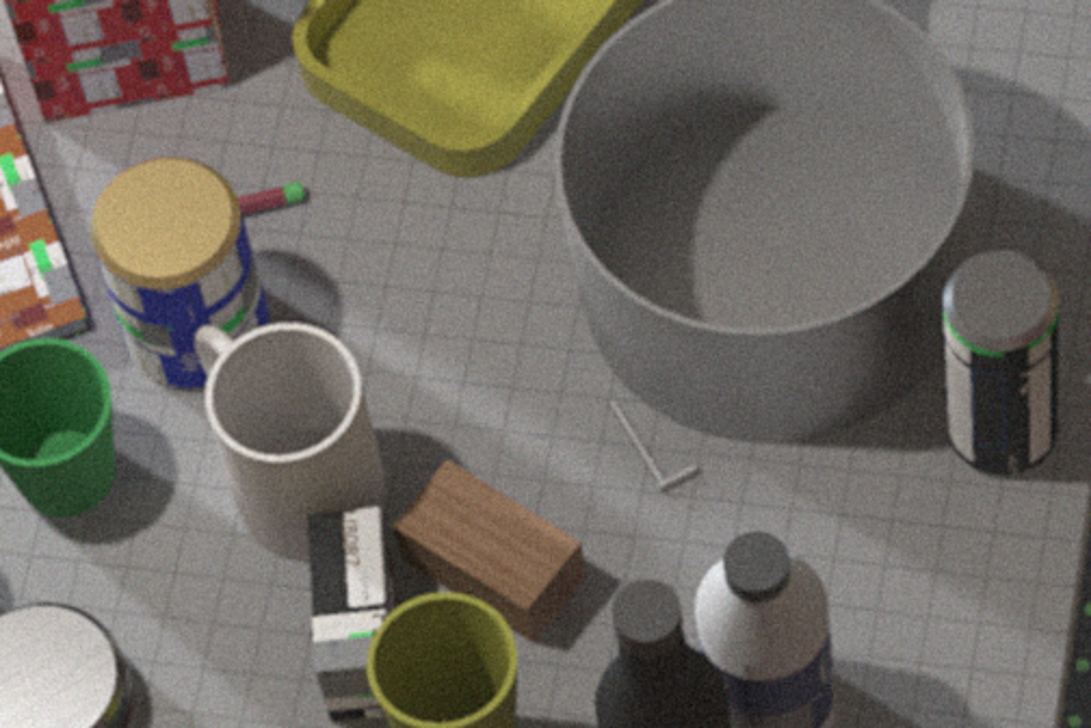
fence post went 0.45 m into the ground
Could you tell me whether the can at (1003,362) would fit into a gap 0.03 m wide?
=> No.
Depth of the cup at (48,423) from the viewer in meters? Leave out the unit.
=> 2.56
